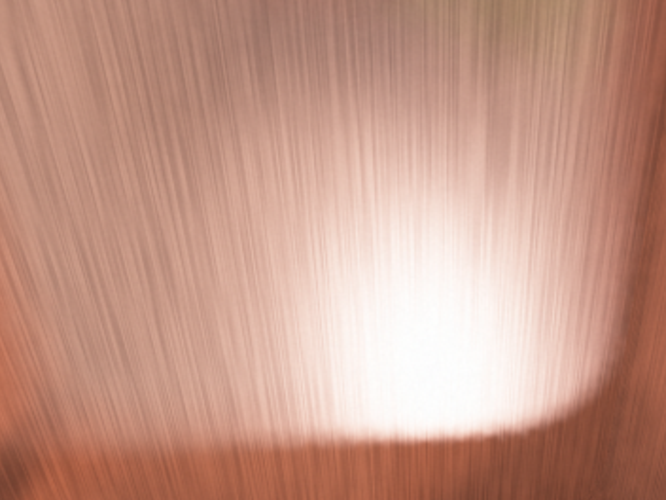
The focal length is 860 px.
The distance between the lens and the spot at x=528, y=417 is 20 cm.
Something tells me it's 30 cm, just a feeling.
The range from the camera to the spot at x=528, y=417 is 20 cm.
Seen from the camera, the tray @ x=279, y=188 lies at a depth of 16.2 cm.
